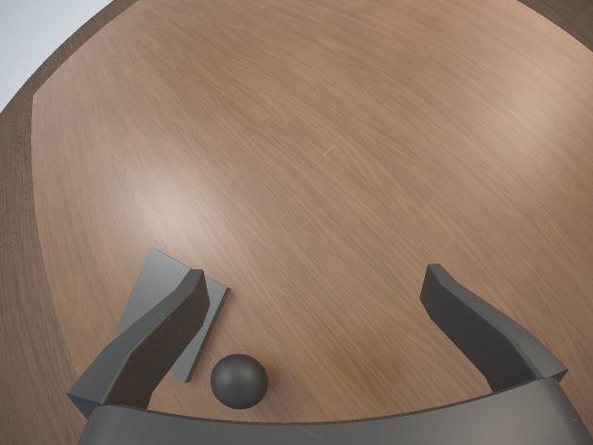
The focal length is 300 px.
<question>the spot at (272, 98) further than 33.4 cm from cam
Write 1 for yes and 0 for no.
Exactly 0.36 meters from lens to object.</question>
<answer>1</answer>
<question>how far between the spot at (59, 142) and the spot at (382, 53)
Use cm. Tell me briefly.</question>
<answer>60.3 cm</answer>
